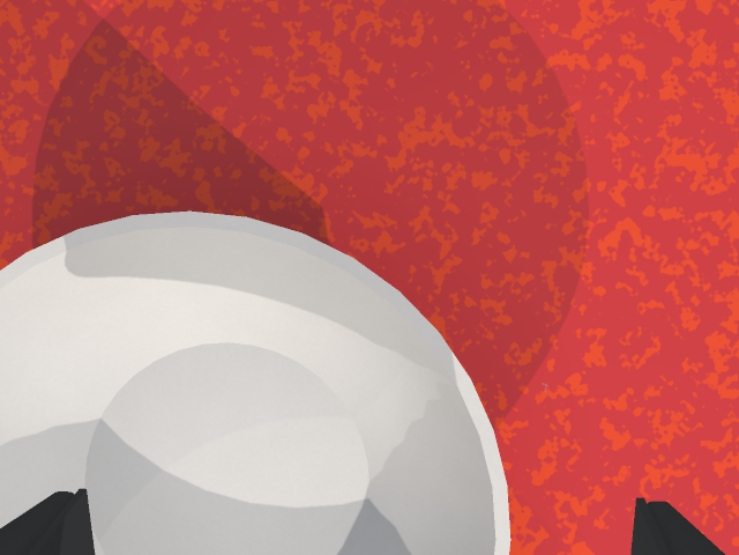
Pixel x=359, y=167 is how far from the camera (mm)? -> around 190 millimetres
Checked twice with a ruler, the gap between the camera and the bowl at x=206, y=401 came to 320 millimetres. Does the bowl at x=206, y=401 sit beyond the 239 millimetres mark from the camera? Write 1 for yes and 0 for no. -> 1
